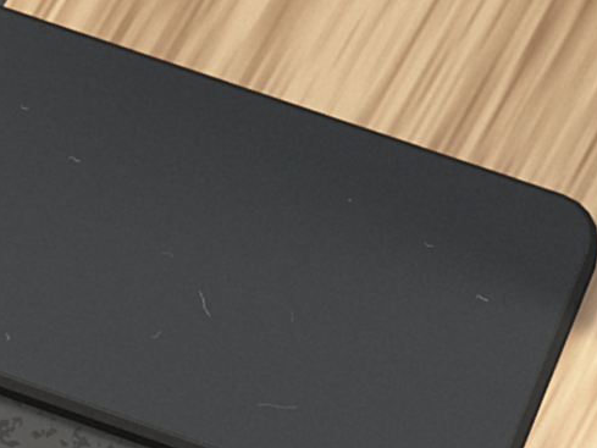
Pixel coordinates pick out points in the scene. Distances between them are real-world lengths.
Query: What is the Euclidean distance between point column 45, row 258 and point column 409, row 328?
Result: 6.8 centimeters
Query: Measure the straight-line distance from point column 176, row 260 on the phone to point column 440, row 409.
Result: 5.7 centimeters
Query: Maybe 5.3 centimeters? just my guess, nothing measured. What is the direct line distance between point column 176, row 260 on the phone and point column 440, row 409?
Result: 5.7 centimeters
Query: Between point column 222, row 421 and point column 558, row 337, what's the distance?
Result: 6.3 centimeters
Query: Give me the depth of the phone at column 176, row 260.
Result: 83.3 centimeters
